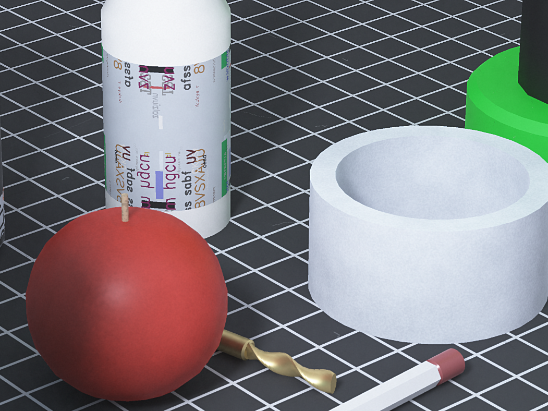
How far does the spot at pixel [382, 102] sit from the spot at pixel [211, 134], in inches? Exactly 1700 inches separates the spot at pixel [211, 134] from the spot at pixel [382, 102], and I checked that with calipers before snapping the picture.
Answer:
That 1700 inches doesn't fit this picture. I'd estimate 6.5 inches.
